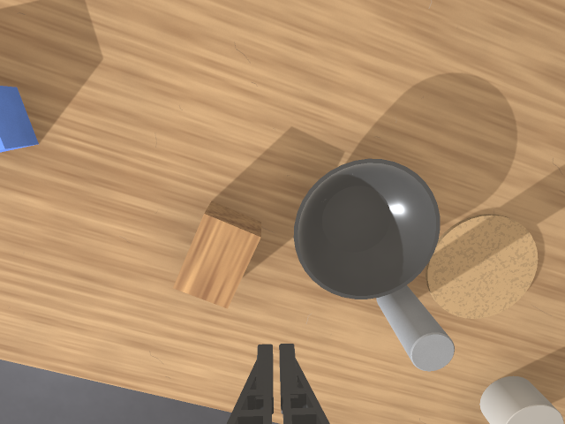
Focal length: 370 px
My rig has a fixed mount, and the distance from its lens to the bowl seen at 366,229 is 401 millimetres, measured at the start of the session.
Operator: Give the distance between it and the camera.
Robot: 401 millimetres.
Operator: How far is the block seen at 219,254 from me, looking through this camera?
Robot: 353 millimetres.
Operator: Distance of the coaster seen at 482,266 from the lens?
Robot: 420 millimetres.
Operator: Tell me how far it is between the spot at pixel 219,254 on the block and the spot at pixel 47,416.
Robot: 1709 millimetres.
